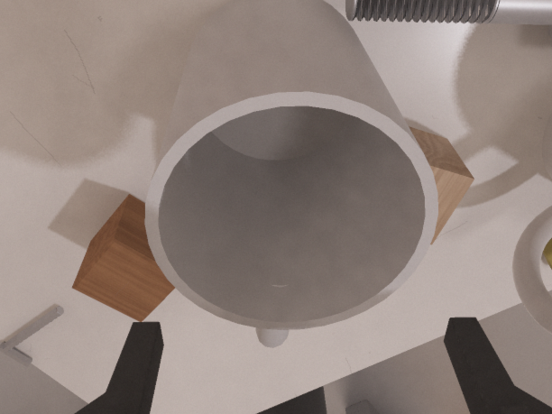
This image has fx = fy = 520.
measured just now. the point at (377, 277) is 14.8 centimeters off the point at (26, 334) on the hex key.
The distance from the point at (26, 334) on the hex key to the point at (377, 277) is 14.8 centimeters.
